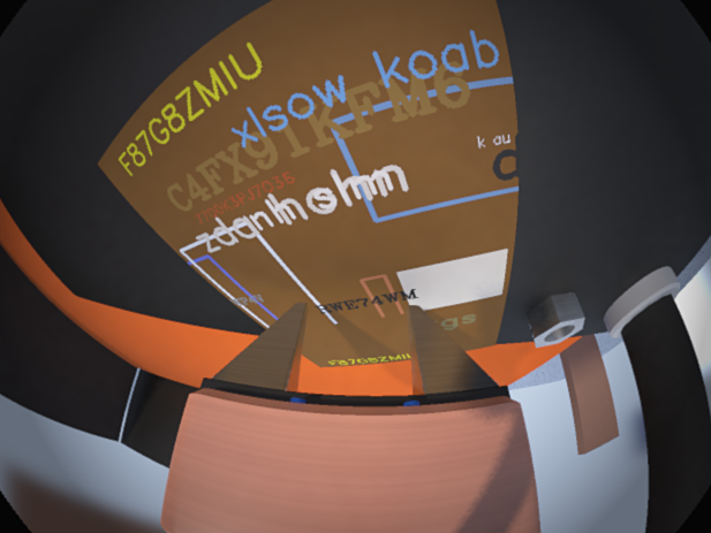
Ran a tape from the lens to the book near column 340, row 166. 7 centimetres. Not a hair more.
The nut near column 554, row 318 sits 12 centimetres from the camera.
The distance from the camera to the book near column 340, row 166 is 7 centimetres.
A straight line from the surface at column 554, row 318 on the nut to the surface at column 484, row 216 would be 10 centimetres long.
